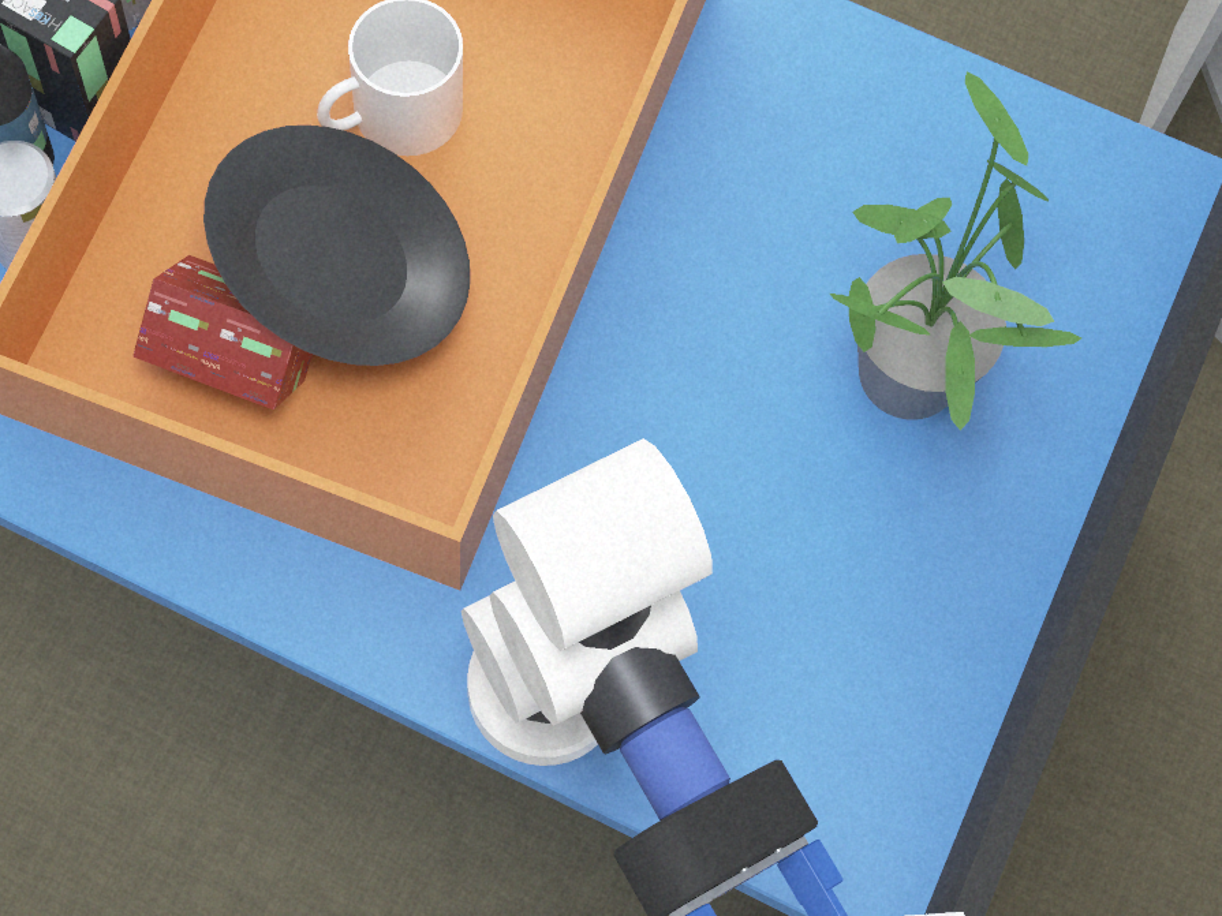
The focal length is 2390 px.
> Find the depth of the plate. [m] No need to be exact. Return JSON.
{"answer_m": 1.9}
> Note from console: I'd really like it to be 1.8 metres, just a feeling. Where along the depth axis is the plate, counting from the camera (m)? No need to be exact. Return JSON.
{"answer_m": 1.9}
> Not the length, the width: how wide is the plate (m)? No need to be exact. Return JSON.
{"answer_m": 0.2}
